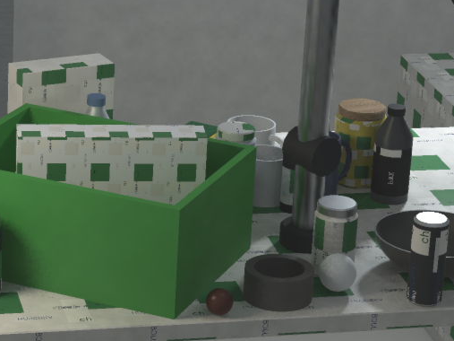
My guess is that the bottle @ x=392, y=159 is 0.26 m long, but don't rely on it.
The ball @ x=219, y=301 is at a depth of 2.87 m.
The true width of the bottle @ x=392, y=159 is 0.06 m.
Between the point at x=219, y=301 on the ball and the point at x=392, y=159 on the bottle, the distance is 0.57 m.
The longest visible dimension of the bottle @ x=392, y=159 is 0.17 m.
